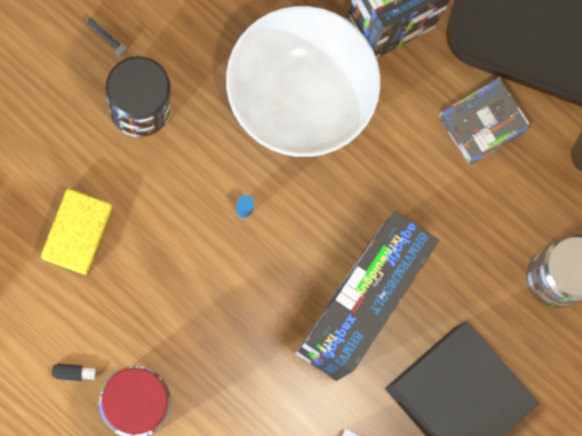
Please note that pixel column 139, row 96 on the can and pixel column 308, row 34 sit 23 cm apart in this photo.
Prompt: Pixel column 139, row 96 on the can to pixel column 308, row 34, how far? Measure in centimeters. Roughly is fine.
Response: 23 cm

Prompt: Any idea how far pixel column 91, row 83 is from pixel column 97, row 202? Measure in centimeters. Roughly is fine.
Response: 15 cm

